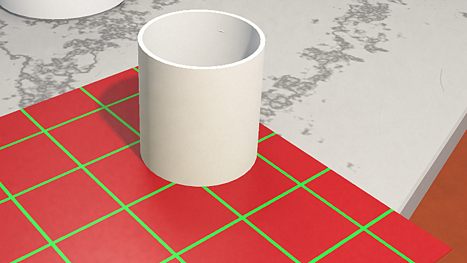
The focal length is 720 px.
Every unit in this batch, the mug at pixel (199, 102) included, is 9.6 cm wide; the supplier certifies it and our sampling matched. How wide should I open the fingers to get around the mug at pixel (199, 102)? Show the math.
True size = 9.6 cm (given)
Answer: 9.6 cm
